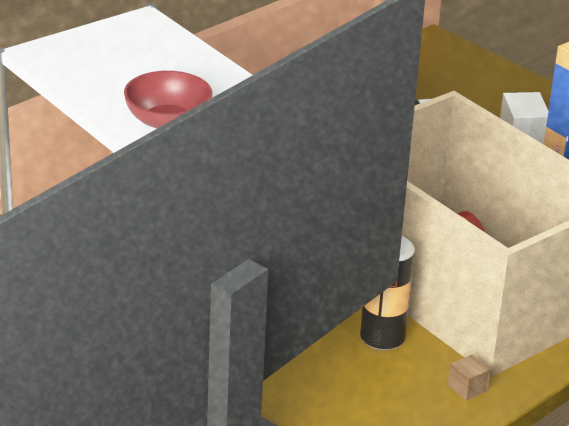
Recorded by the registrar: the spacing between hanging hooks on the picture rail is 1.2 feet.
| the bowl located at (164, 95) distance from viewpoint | 6.2 feet |
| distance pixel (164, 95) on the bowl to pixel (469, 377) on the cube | 1.5 feet |
